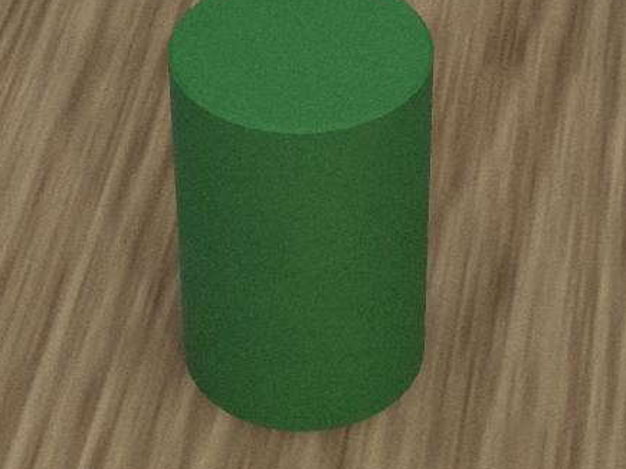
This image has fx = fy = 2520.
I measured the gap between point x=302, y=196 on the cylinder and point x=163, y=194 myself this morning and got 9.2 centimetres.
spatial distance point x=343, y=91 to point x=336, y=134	0.9 centimetres
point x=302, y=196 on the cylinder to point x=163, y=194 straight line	9.2 centimetres
